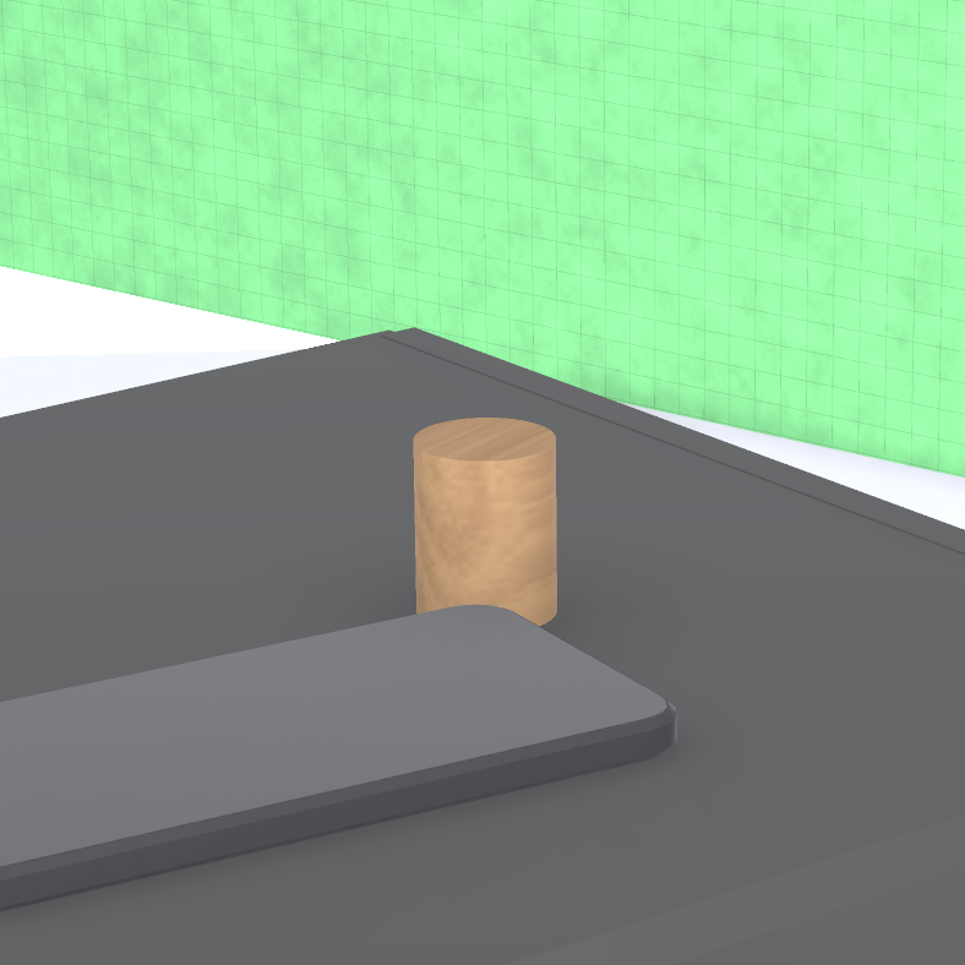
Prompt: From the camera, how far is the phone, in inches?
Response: approx. 32.9 in

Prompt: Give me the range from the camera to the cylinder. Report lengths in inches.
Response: approx. 35.9 in

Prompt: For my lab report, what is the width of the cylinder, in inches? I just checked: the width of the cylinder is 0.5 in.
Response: 0.5 in

